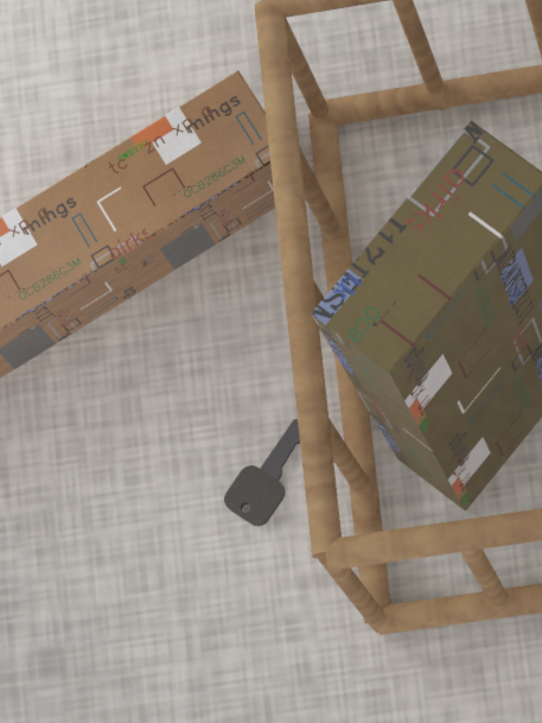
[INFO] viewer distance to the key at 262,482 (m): 1.28
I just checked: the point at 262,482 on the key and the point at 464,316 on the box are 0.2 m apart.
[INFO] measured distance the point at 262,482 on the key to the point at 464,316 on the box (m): 0.2
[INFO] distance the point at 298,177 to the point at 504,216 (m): 0.12
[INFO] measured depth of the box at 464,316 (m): 1.08
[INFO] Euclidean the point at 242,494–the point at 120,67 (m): 0.19
